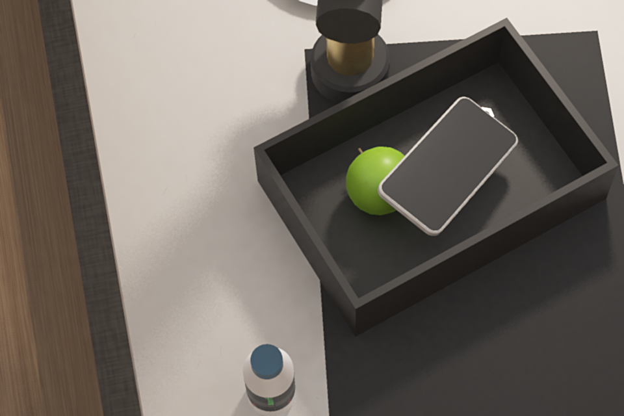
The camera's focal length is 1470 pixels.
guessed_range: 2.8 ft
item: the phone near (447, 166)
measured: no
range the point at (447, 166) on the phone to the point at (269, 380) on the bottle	0.9 ft.
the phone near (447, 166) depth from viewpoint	4.8 ft.
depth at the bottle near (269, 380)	4.4 ft.
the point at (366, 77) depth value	5.1 ft.
